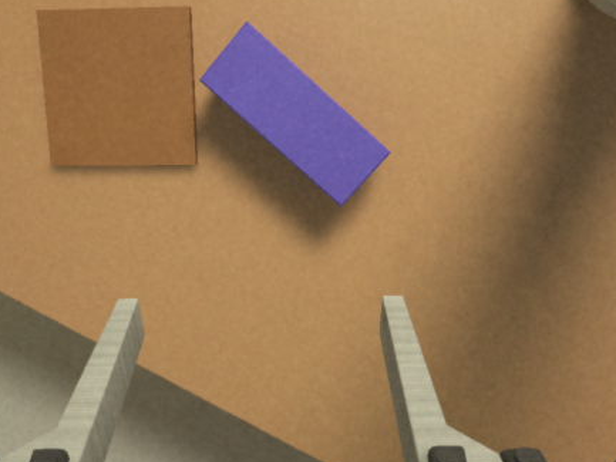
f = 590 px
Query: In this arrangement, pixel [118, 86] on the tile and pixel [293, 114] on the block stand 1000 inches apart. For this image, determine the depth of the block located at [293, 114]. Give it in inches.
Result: 12.2 inches
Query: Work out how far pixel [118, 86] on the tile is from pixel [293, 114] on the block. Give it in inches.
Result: Roughly 4.5 inches. The 1000 inches figure must have the wrong number or unit.
